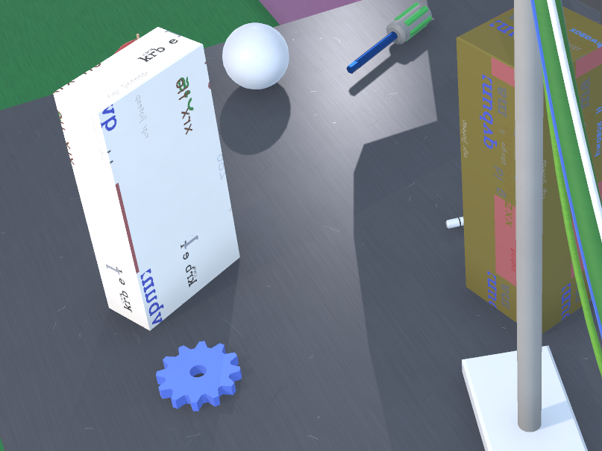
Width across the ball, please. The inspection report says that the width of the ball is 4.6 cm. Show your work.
True span ≈ 4.6 cm (your figure)
No estimate is needed, so the answer is 4.6 cm.
